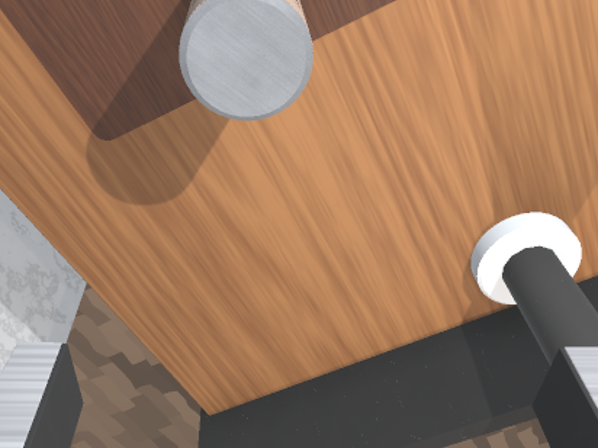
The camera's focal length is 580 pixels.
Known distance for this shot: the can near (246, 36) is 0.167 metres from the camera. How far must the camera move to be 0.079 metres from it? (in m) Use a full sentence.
That would be 0.088 metres.
